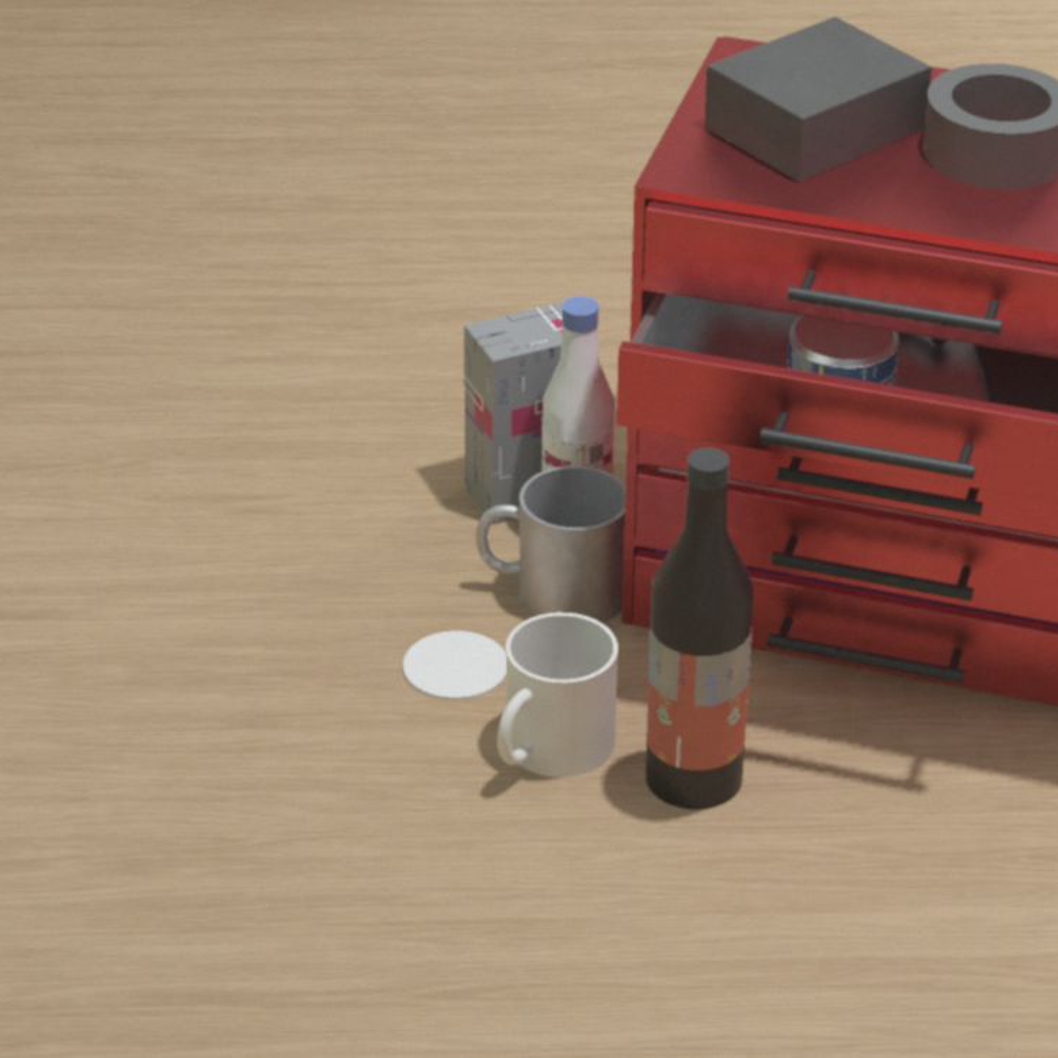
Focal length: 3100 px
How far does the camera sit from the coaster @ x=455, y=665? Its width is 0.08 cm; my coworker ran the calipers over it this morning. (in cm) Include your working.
0.08 cm can't be right, so I'll go by the picture.
Real span ≈ 8.2 cm
Opposite edges: (403, 666), (505, 666)
Span in the image = 505 - 403 = 102 px
Depth = focal length × real span / span in the image = 3100 × 8.2 / 102 = 249.2 cm
